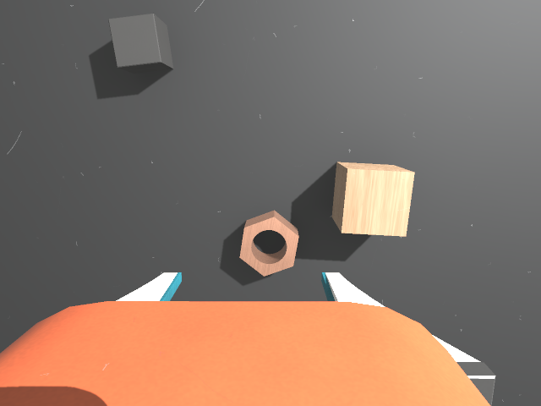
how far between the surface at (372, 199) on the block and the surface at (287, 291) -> 0.104 m
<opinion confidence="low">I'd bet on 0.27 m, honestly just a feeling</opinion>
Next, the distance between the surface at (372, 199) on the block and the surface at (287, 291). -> 0.104 m
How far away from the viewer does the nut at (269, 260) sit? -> 0.265 m
